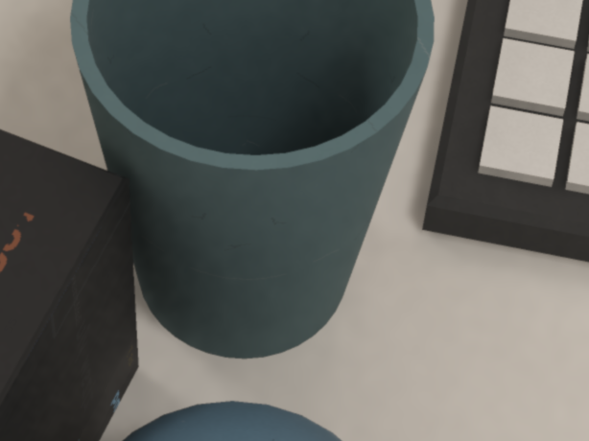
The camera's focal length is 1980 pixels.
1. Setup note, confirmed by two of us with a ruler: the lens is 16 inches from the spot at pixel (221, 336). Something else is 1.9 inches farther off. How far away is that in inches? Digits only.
17.9
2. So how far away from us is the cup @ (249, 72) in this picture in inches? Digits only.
16.1
